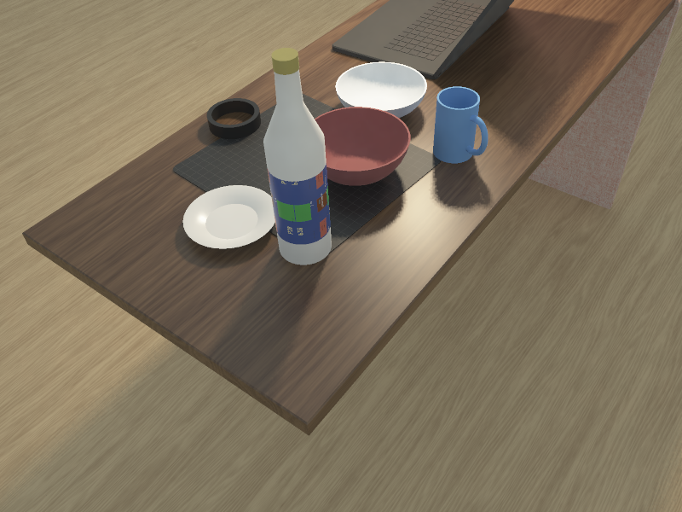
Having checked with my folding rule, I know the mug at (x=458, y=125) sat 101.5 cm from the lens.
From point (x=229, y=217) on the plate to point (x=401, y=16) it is 69.6 cm.
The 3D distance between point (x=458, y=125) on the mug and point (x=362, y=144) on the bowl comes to 16.6 cm.
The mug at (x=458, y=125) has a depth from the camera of 101.5 cm.
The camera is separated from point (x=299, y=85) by 75.3 cm.
